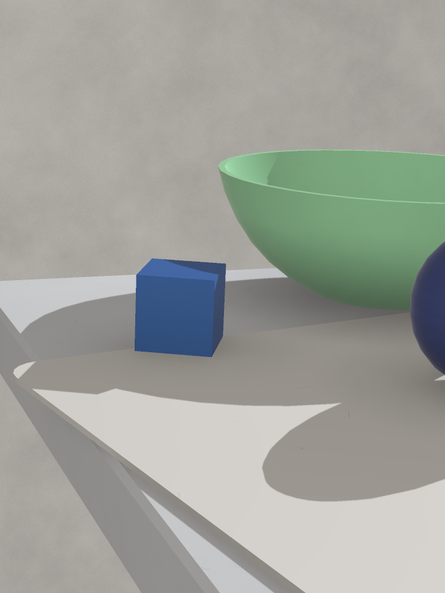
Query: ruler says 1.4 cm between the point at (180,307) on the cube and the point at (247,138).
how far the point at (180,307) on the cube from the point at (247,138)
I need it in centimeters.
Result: About 40.6 cm, going by the photo. Is 1.4 cm a typo?
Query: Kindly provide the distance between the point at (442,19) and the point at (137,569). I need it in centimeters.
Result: approximately 62.3 cm
